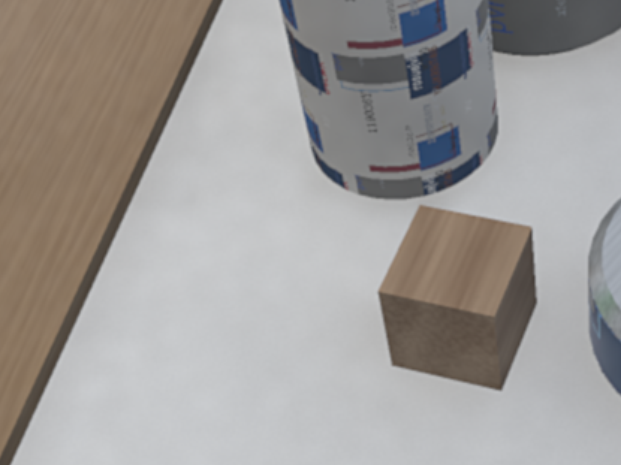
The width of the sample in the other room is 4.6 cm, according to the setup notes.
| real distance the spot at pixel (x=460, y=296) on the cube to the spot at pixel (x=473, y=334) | 1.2 cm |
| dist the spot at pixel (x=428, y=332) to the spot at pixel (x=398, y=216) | 7 cm |
